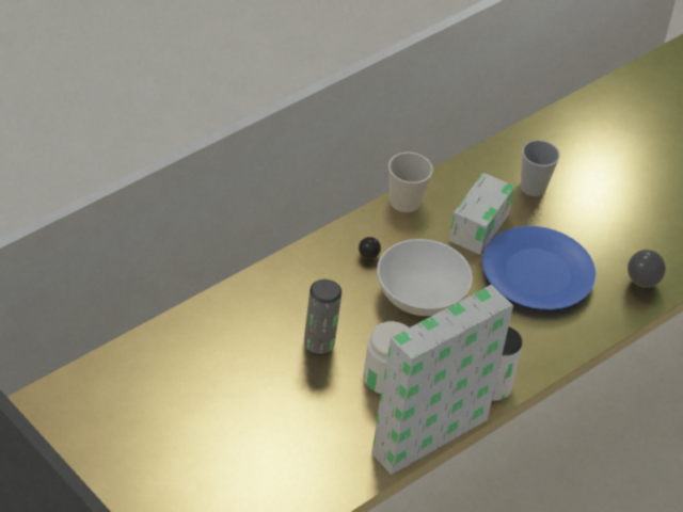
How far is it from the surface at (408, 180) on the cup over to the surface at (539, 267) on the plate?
Roughly 0.29 m

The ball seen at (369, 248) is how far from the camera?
Roughly 3.59 m

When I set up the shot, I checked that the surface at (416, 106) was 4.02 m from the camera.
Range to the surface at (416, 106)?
4.02 m

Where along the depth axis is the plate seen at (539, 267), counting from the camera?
Roughly 3.64 m

